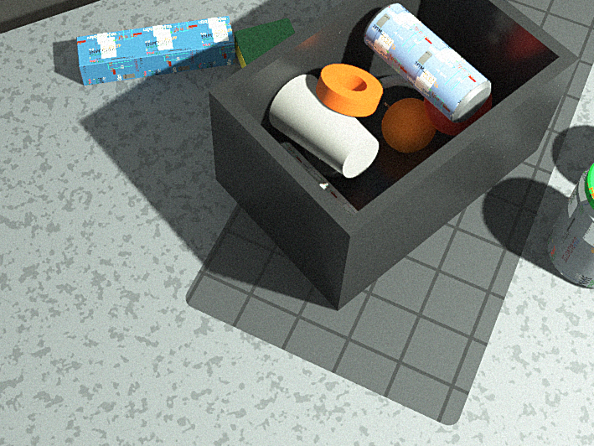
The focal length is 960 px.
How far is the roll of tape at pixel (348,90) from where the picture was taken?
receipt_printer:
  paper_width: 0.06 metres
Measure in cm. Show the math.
Actual span ~ 6.2 cm
Endpoints: (319, 78), (378, 102)
Span in pixels = sqrt((378 - 319)**2 + (102 - 78)**2) = 64 px
Distance = focal length * actual span / span in pixels = 960 * 6.2 / 64 = 93.0 cm
